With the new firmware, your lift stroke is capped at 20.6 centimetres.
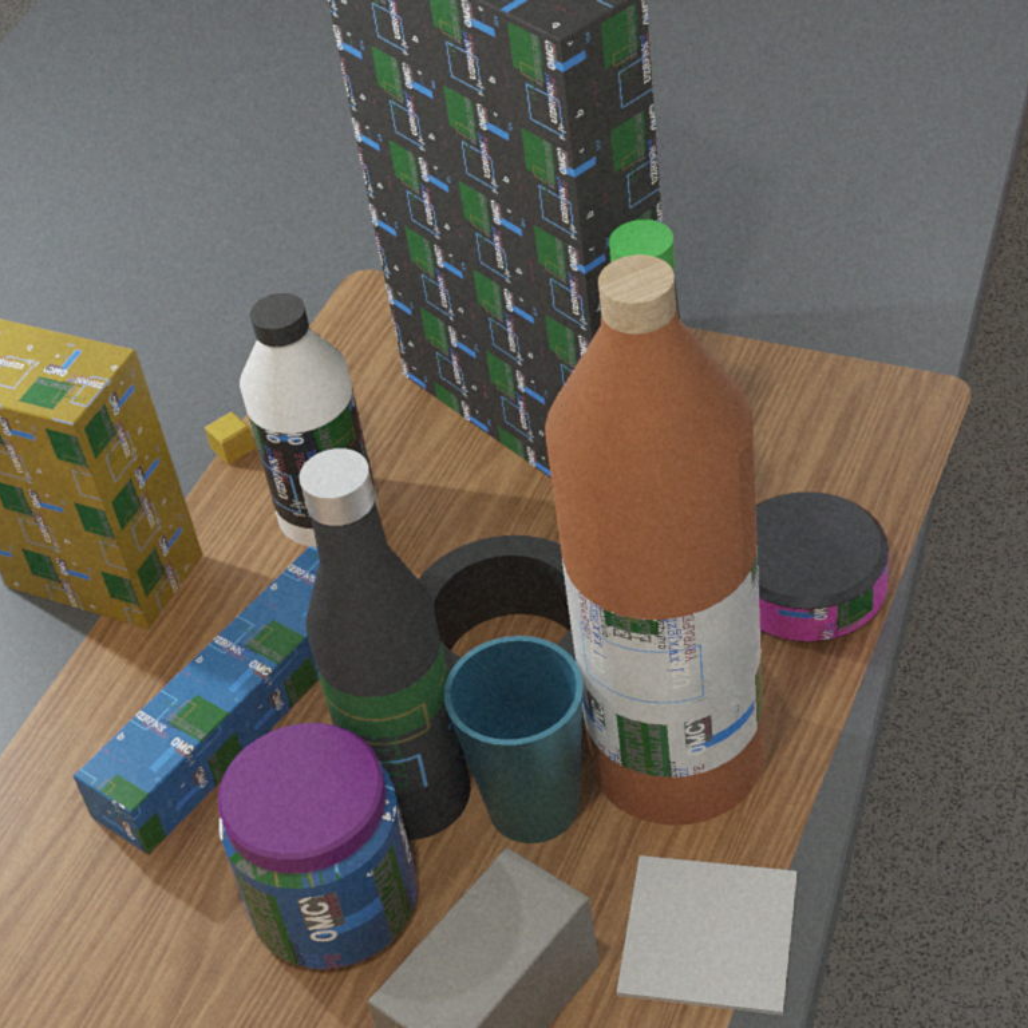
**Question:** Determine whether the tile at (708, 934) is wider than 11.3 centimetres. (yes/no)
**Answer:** no

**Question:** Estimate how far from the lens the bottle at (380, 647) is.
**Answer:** 87.7 centimetres

